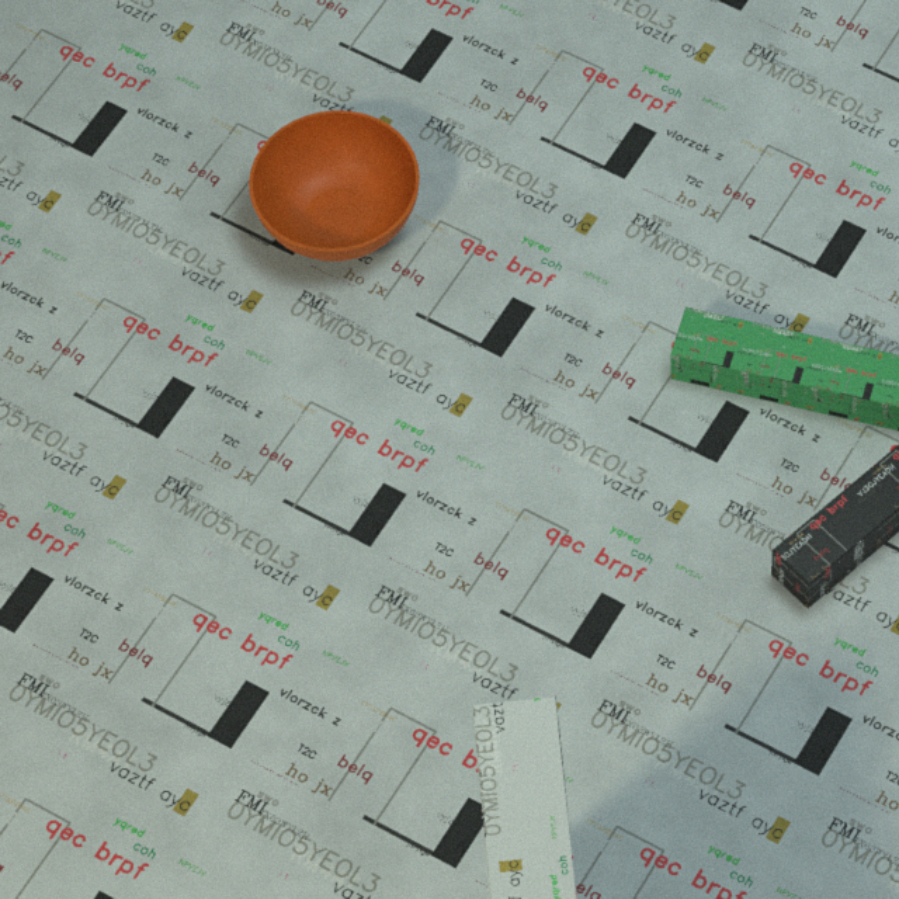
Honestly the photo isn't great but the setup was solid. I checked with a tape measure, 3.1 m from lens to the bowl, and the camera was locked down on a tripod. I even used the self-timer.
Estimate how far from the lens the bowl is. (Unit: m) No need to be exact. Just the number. 3.1
